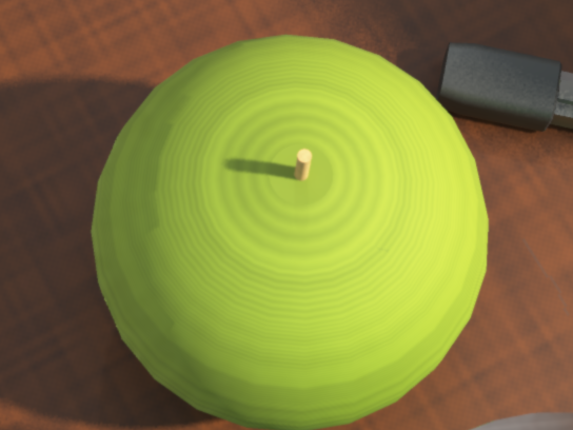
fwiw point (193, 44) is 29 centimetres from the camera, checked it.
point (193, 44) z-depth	29 centimetres
